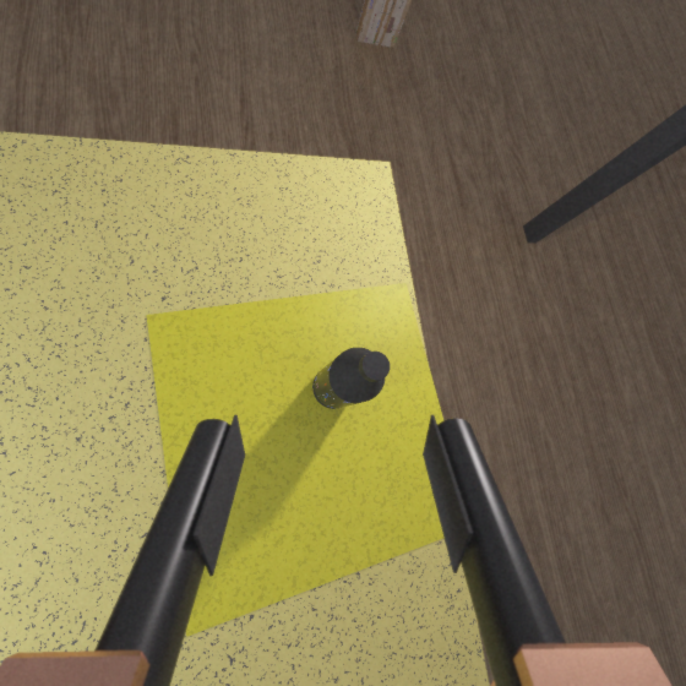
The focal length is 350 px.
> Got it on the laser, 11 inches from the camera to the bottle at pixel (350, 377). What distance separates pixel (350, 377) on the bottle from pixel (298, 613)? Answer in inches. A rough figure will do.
9
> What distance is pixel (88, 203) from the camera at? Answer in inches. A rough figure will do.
15
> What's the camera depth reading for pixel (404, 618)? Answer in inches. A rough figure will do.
14
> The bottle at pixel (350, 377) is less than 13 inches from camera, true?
yes
